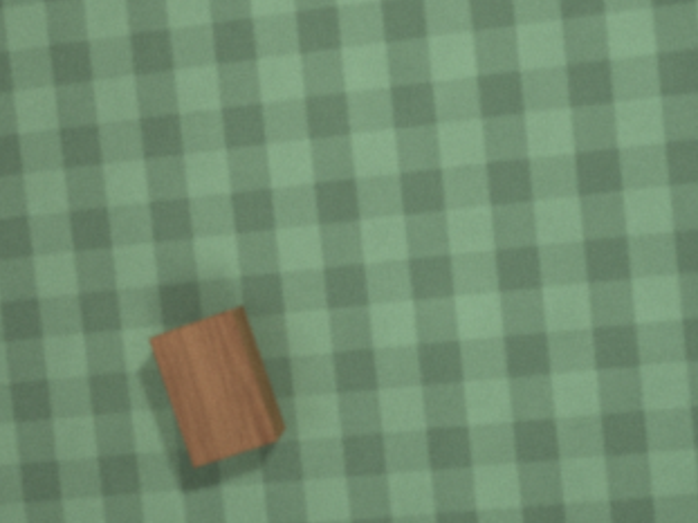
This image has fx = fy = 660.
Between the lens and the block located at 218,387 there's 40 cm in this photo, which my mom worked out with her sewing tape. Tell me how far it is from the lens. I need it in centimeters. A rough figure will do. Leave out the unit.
40

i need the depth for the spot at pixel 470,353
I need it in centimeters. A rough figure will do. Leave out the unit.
41

